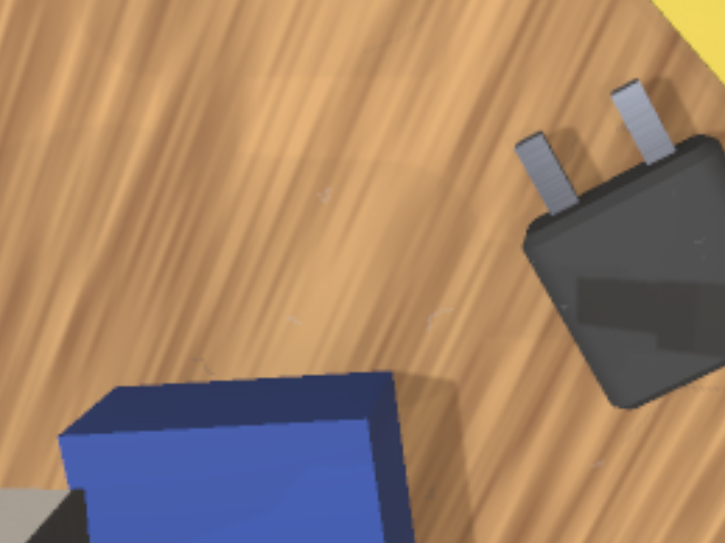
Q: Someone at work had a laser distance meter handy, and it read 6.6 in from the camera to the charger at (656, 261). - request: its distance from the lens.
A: 6.6 in.
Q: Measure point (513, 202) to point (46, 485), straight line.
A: 4.6 in.
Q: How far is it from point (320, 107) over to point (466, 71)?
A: 1.1 in.
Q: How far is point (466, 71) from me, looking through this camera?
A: 7.2 in.
